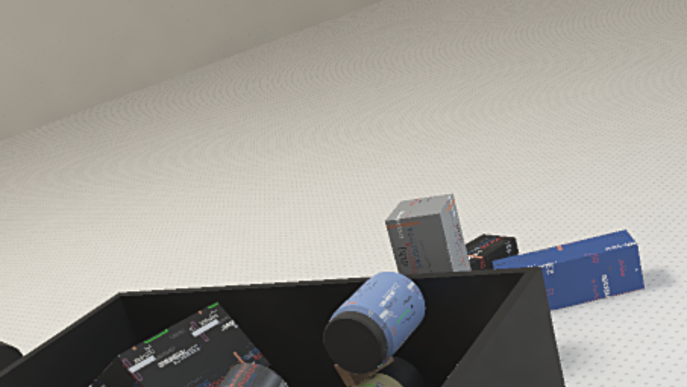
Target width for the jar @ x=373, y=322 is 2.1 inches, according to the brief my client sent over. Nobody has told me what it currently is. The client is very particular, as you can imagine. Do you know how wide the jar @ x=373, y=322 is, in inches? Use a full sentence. The physical width of the jar @ x=373, y=322 comes out to 2.7 inches.
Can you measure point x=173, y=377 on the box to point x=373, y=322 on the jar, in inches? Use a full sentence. The vector from point x=173, y=377 on the box to point x=373, y=322 on the jar has a length of 8.2 inches.
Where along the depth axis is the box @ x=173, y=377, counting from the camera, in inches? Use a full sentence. Relative to the camera, the box @ x=173, y=377 sits at a depth of 38.6 inches.
